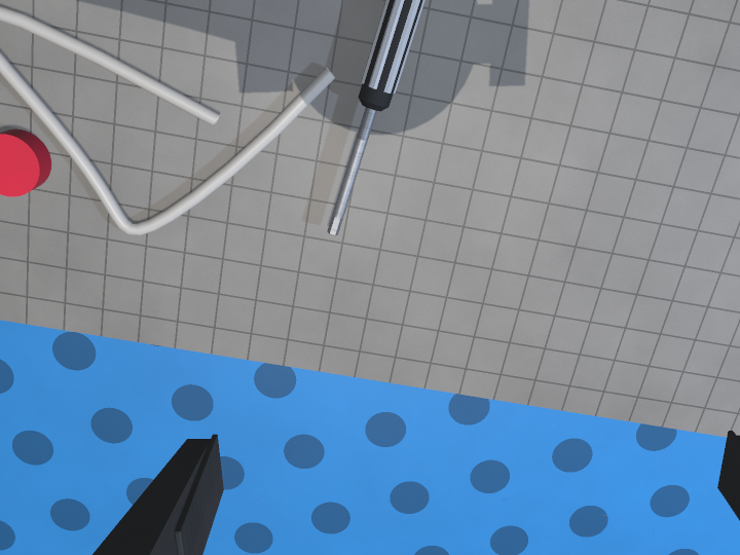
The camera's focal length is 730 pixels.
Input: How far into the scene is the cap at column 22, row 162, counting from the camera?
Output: 361 mm
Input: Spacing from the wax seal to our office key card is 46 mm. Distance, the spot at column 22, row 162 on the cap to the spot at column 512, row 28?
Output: 251 mm
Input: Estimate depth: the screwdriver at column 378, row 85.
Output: 348 mm
